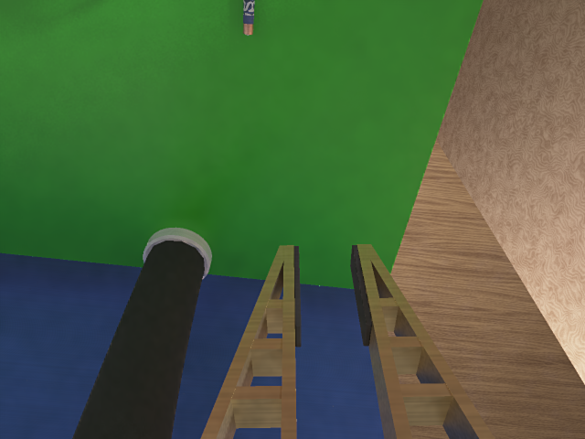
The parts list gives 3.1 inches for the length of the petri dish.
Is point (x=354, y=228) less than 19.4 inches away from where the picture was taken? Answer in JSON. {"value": false}
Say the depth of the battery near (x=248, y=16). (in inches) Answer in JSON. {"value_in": 17.2}
